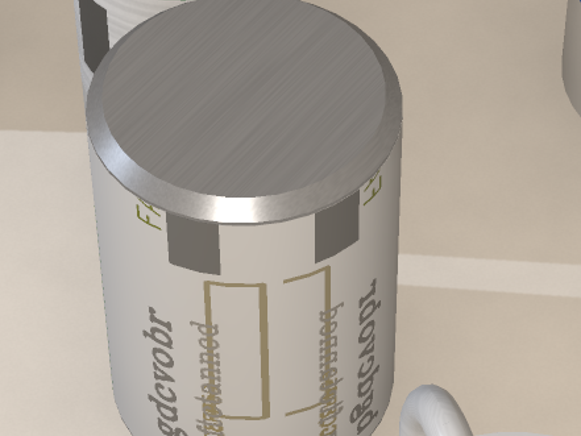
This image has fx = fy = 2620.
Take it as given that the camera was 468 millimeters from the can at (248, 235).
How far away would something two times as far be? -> 936 millimeters
